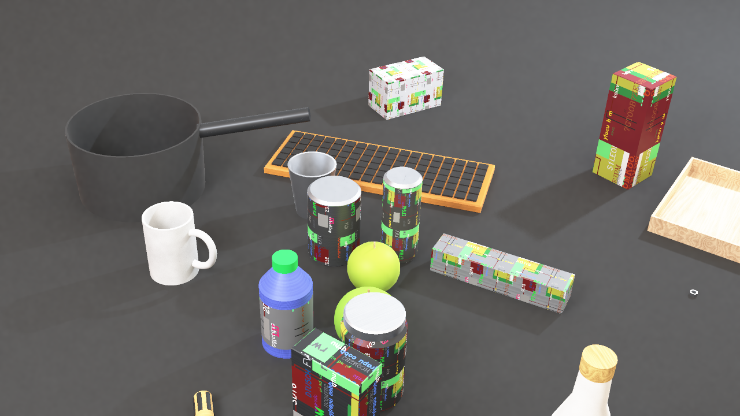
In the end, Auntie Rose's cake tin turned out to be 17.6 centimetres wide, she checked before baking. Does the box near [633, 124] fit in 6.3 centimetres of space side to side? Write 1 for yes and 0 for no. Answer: 0
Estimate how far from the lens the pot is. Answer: That's 141.1 centimetres.
